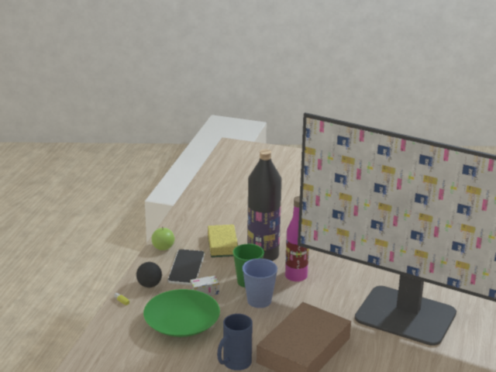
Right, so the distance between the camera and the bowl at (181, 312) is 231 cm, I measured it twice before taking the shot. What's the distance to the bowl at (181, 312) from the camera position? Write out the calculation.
Depth = 231.0 cm, as given
So the depth is 231.0 cm.
